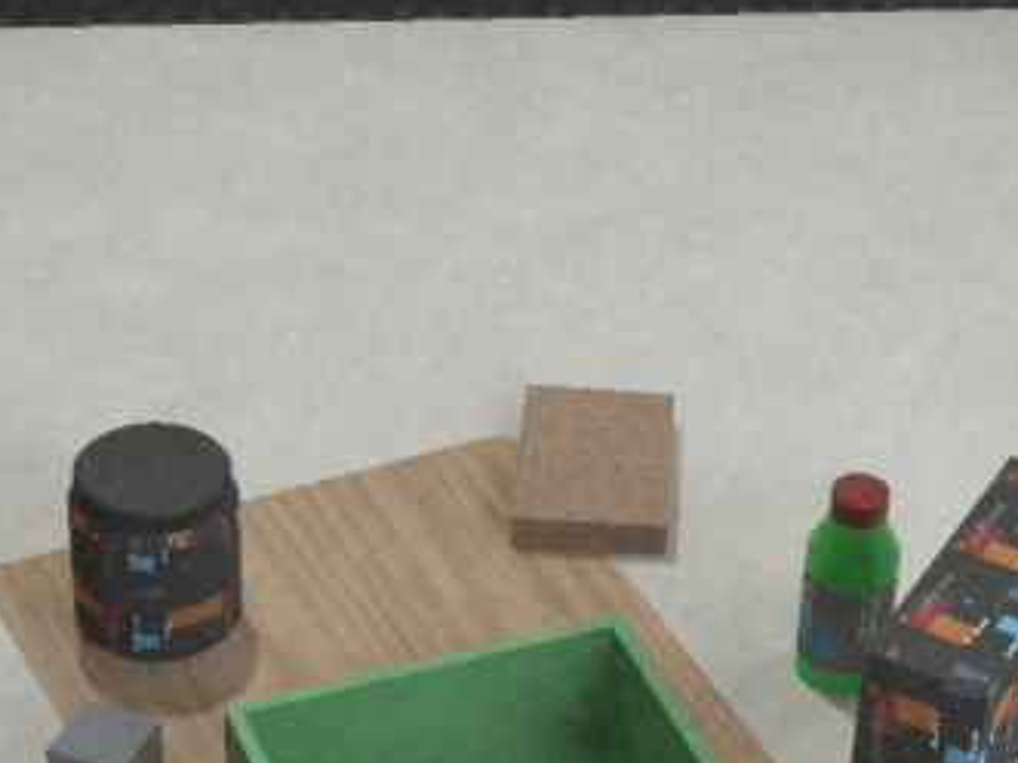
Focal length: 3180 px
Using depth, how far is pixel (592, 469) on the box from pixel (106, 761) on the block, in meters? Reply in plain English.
Roughly 0.35 metres in a straight line.
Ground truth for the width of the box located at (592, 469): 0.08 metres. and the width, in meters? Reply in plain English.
0.08 metres
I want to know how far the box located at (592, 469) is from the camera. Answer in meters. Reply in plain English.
The camera is 1.69 metres from the box located at (592, 469).
